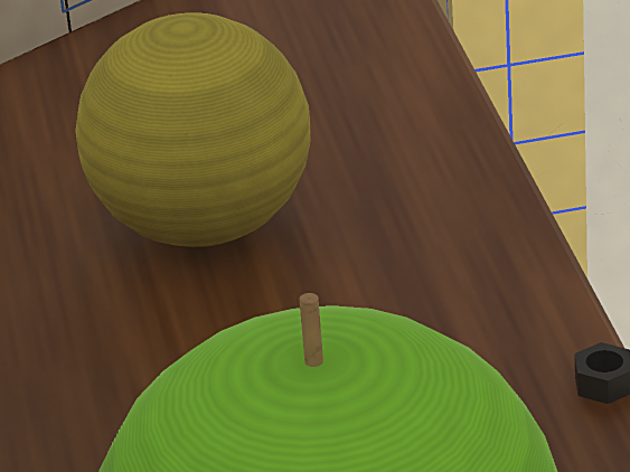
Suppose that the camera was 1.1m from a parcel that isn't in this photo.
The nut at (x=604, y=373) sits 0.432m from the camera.
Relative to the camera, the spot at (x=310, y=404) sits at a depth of 0.338m.
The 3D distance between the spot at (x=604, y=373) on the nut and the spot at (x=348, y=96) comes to 0.115m.
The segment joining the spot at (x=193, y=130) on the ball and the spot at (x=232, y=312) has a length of 0.034m.
